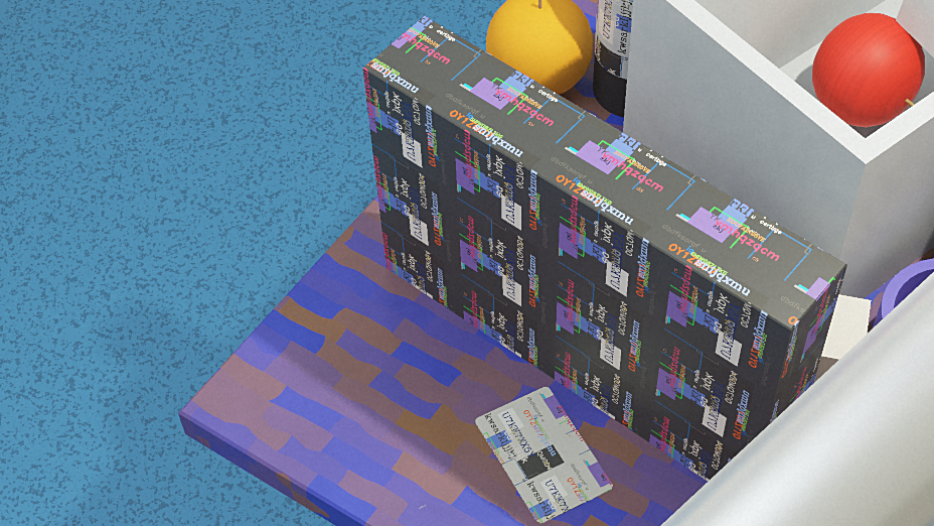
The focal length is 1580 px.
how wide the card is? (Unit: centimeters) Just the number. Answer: 5.4
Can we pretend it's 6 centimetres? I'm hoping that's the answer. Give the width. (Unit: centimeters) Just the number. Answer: 5.4
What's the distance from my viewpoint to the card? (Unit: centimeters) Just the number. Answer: 99.4
